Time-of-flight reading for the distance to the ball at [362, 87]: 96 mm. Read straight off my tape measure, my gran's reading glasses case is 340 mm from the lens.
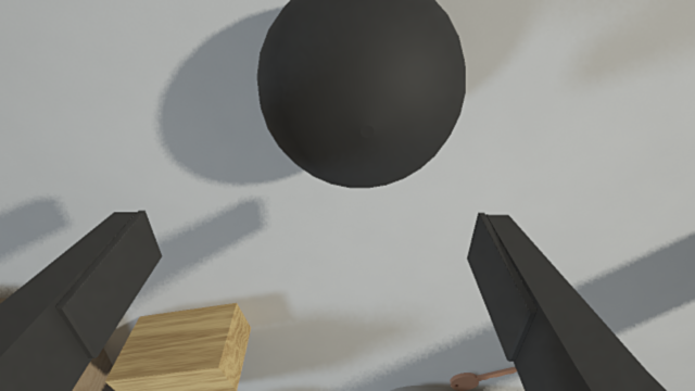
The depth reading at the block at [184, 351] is 233 mm.
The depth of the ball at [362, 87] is 96 mm.
